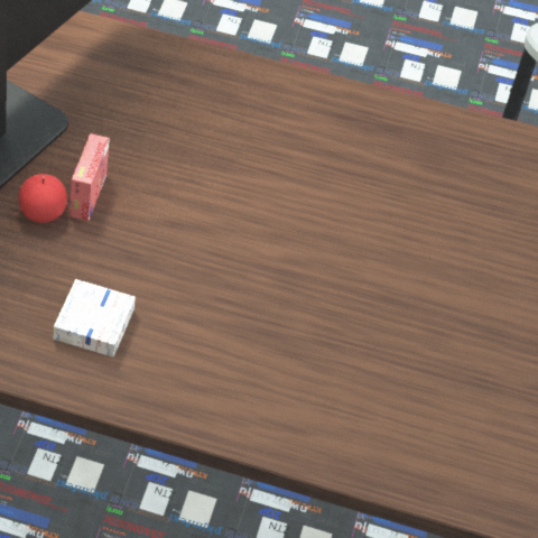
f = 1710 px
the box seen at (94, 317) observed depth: 2.07 m
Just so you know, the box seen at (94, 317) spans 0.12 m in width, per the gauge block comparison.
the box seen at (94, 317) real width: 0.12 m
